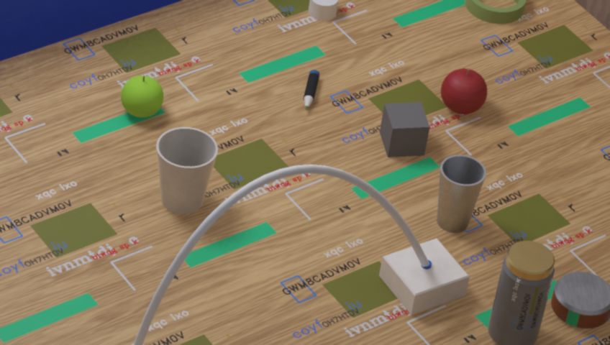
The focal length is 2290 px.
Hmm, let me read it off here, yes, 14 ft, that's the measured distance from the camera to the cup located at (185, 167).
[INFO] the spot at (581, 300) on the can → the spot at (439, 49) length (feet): 3
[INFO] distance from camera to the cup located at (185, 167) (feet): 14
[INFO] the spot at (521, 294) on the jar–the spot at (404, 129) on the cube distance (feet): 2
